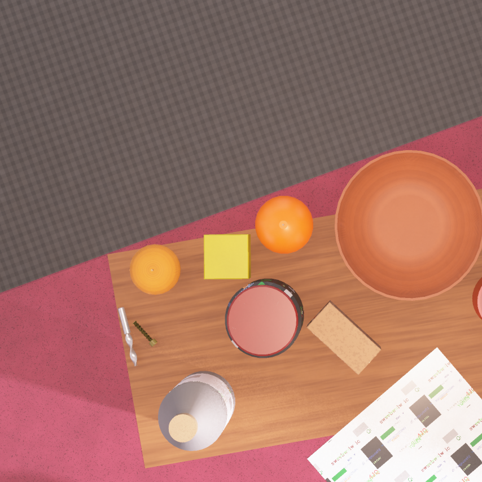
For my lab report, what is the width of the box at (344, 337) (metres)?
about 0.04 meters

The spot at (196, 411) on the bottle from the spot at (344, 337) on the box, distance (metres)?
about 0.25 meters

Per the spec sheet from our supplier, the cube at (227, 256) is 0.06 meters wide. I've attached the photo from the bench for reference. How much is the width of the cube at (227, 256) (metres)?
0.06 meters

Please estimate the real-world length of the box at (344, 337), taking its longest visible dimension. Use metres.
about 0.09 meters

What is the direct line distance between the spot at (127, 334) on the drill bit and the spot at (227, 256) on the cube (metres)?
about 0.18 meters

